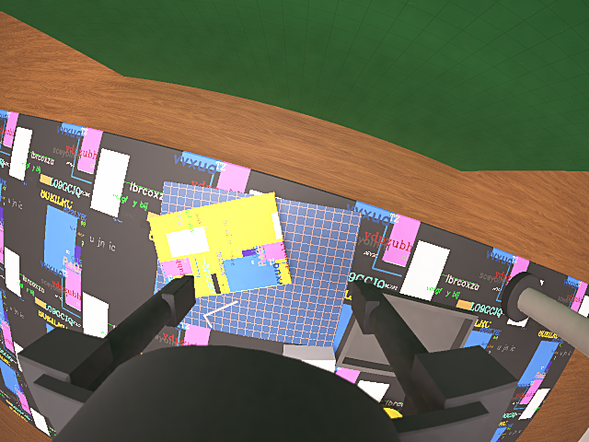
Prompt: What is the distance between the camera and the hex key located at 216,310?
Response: approximately 40.5 cm

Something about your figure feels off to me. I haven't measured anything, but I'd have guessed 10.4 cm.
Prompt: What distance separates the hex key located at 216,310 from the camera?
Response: approximately 40.5 cm

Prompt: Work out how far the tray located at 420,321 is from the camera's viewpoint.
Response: approximately 41.2 cm

